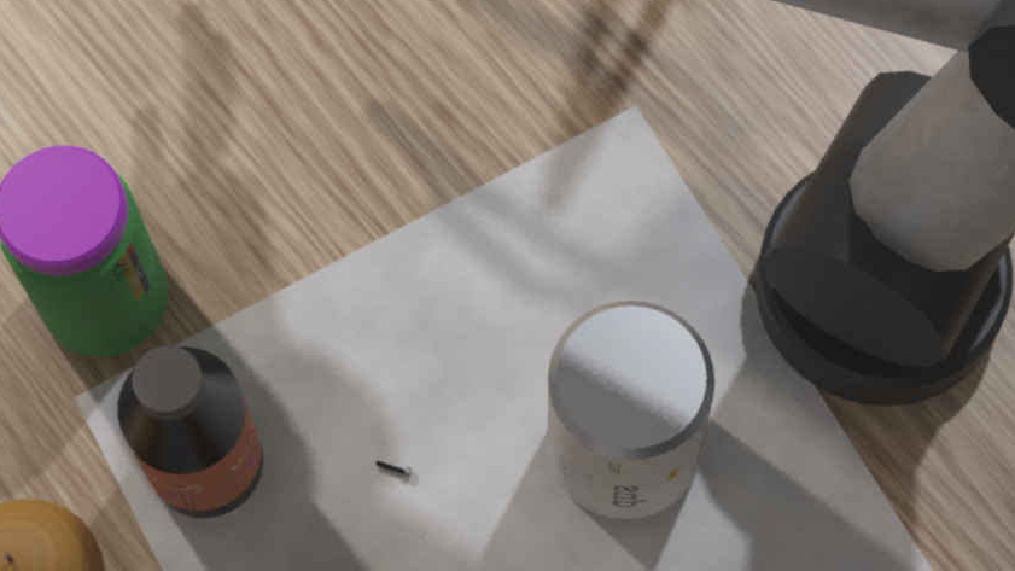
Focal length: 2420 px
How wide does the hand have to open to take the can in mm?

It's about 71 millimetres across.

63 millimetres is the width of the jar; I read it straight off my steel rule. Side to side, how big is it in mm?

63 millimetres

